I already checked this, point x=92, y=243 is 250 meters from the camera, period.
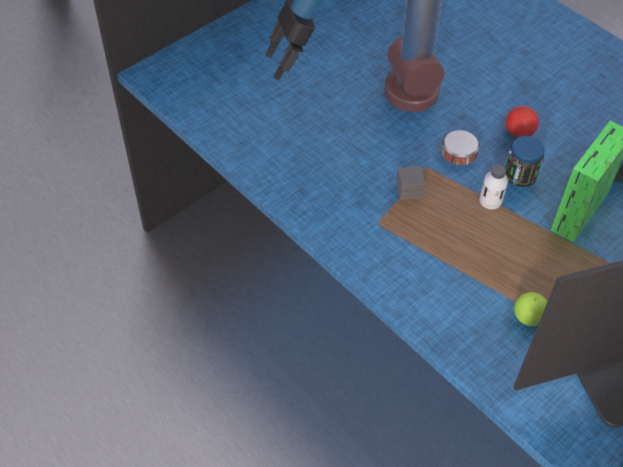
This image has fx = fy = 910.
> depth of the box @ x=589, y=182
1.82 meters
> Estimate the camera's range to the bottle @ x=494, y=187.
1.96 meters
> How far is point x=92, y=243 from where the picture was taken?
It looks closer to 2.75 meters, so I'd double-check that 250 meters.
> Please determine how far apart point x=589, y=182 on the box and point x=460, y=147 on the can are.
0.35 meters
